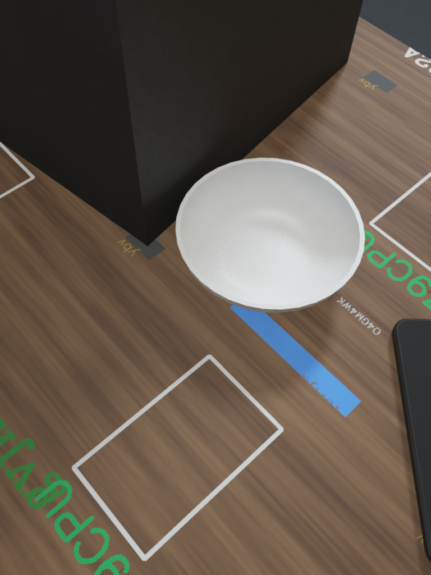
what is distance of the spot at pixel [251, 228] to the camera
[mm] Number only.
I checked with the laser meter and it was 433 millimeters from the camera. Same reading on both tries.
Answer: 433
